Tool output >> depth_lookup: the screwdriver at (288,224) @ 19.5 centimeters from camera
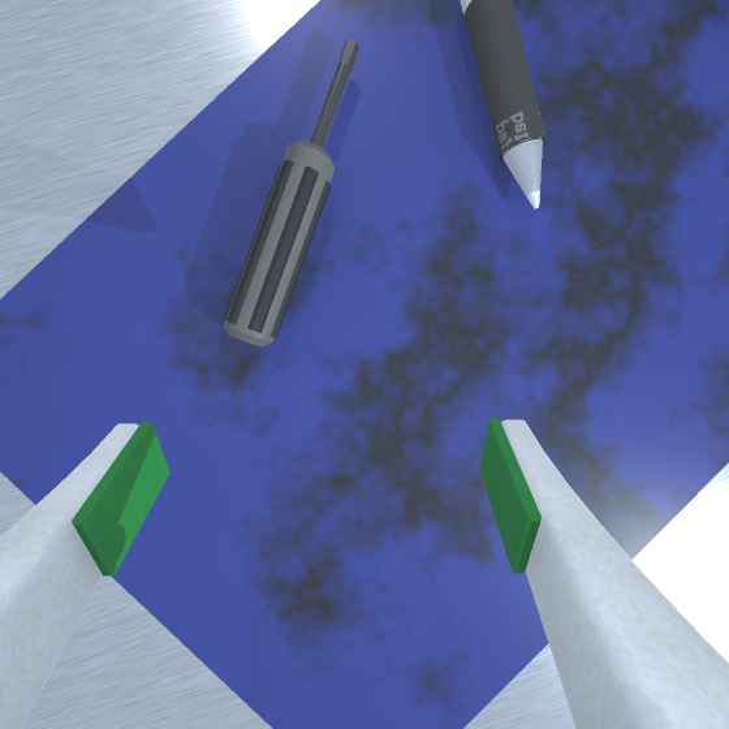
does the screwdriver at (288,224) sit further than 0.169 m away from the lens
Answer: yes
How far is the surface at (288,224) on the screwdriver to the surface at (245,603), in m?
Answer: 0.199 m
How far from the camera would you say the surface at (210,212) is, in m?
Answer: 0.218 m
